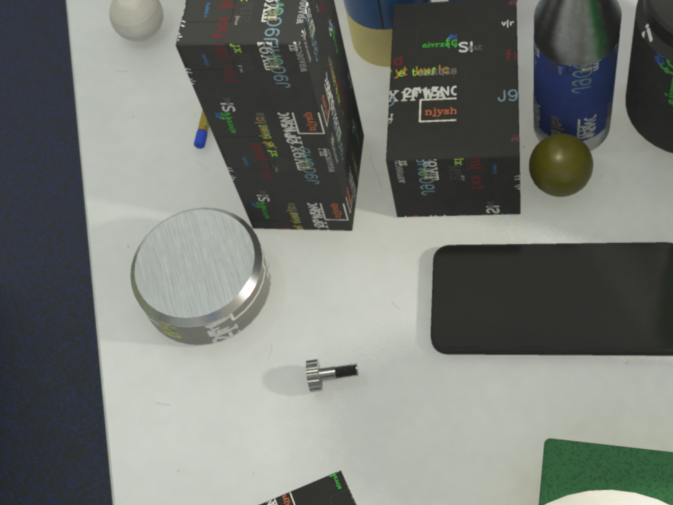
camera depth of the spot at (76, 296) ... 152.1 cm
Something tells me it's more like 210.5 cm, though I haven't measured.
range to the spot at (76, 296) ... 152.1 cm
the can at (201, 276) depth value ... 68.4 cm
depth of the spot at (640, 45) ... 66.1 cm
